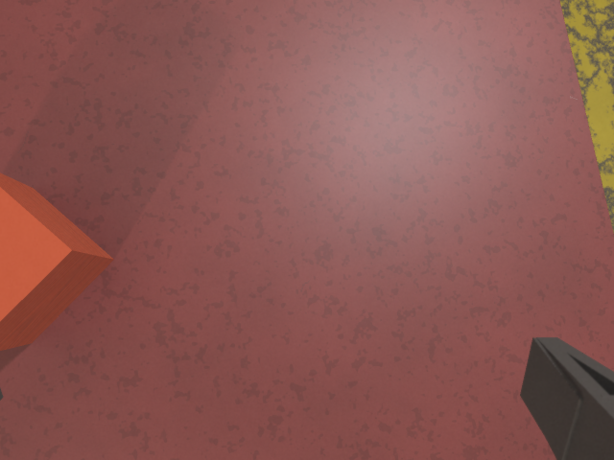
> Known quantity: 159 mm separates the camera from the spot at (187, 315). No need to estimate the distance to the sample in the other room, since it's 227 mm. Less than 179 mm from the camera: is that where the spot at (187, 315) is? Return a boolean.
true
